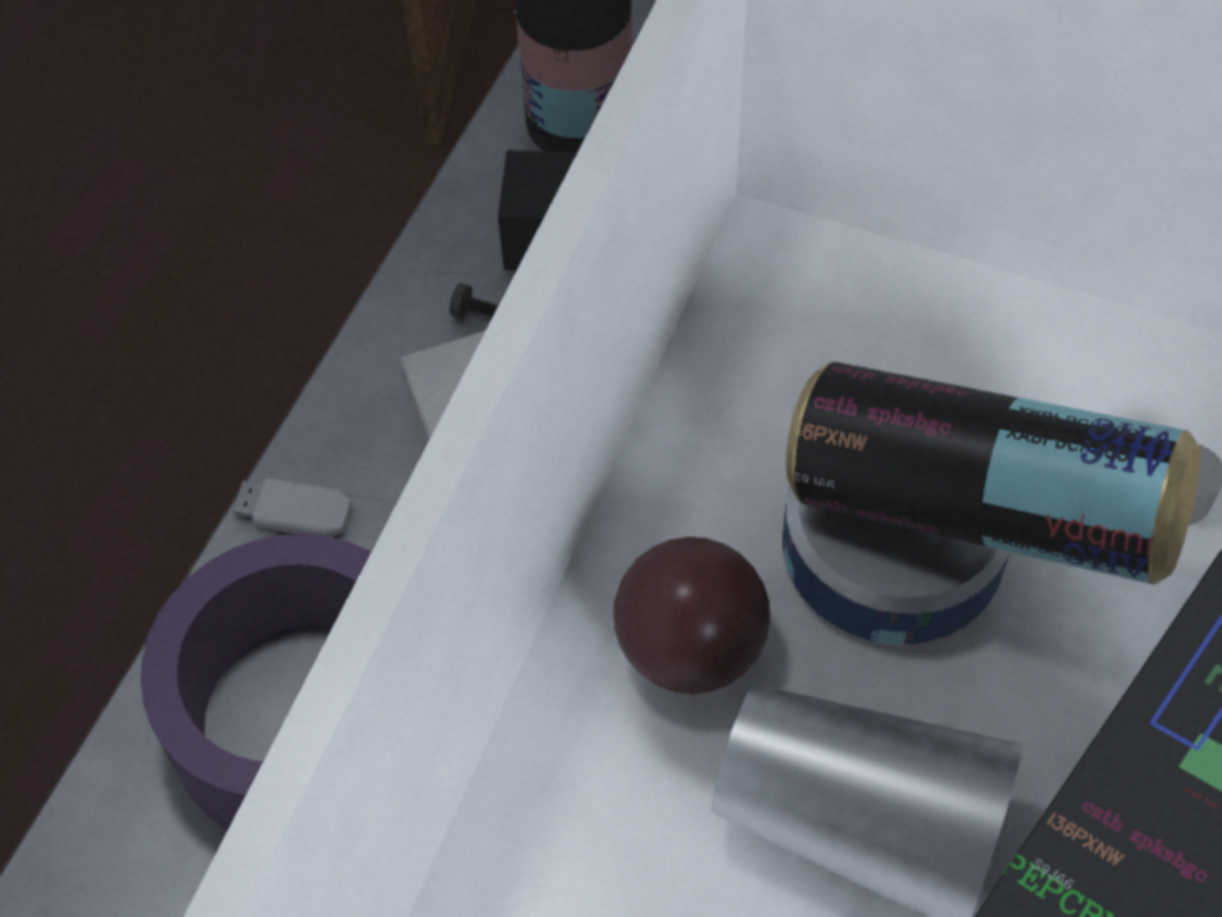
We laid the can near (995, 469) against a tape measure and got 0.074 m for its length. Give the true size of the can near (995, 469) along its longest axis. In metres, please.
0.074
